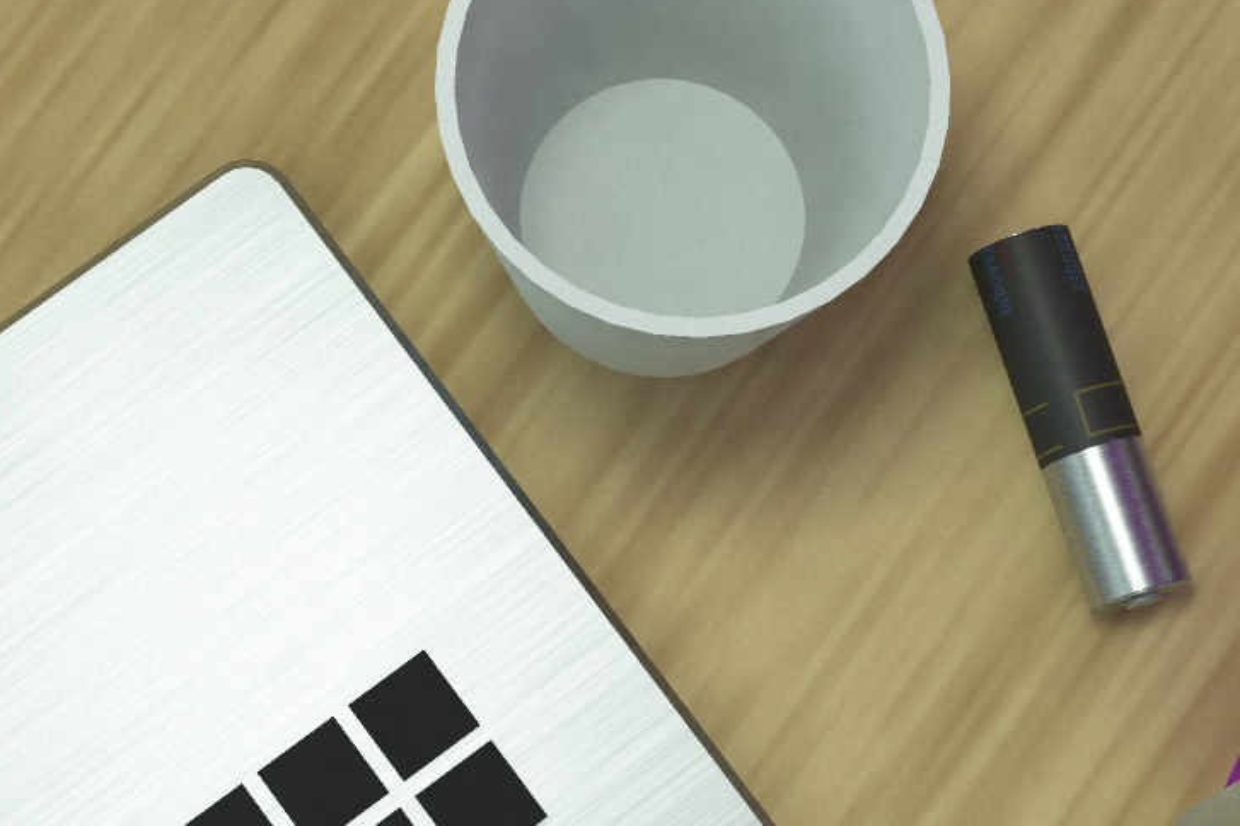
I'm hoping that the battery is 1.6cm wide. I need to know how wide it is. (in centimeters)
1.8cm.

